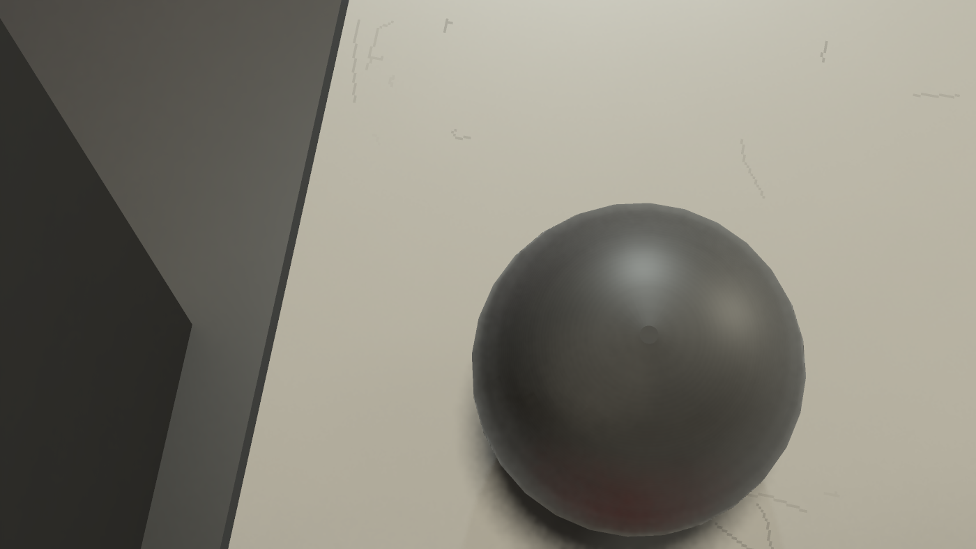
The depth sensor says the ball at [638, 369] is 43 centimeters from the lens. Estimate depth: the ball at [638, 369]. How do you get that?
Distance from the camera: about 43.0 cm, as given
So the depth is 43.0 cm.
